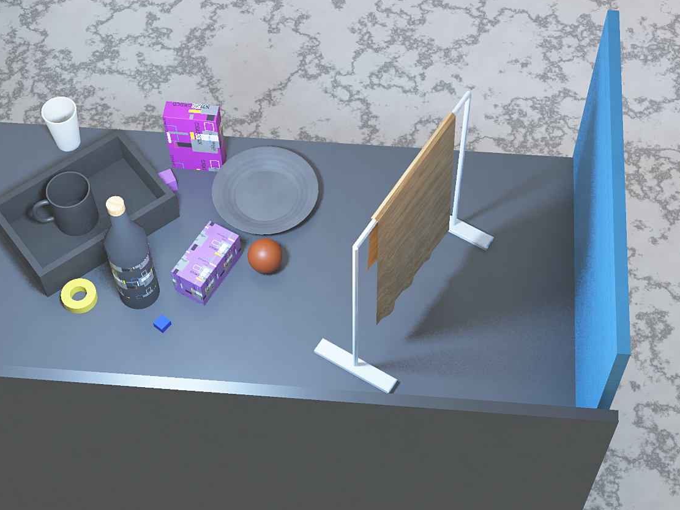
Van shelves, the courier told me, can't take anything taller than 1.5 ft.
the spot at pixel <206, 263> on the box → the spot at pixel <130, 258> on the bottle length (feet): 0.6
